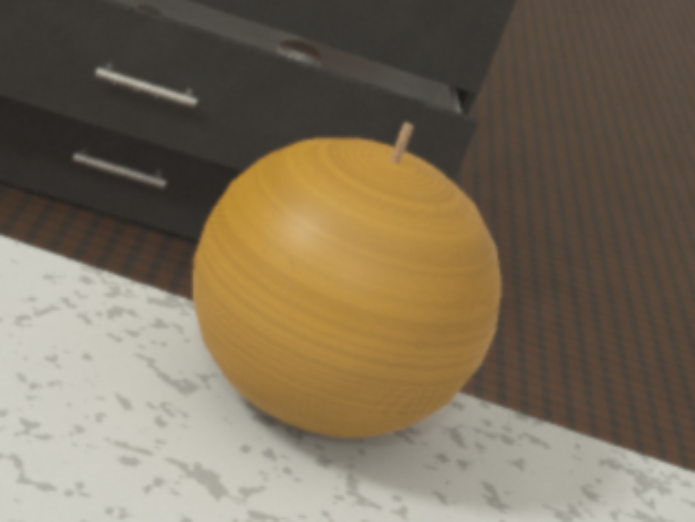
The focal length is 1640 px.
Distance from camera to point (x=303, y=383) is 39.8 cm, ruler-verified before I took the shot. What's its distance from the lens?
Depth: 39.8 cm.
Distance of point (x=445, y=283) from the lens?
39.7 cm from the camera.
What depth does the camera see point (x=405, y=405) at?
Depth: 40.5 cm.
